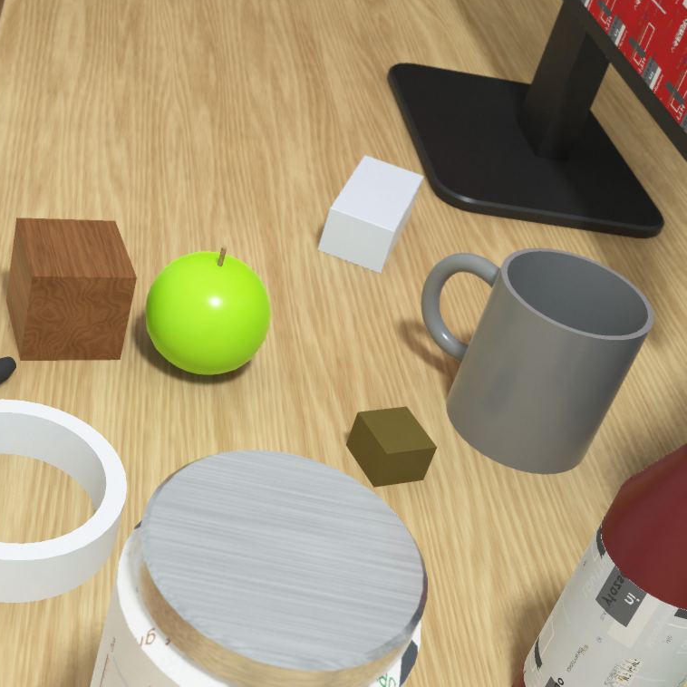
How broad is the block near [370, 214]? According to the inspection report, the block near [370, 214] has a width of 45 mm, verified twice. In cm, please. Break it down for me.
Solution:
Physical size ≈ 4.5 cm (from the question)
So the width is 4.5 cm.
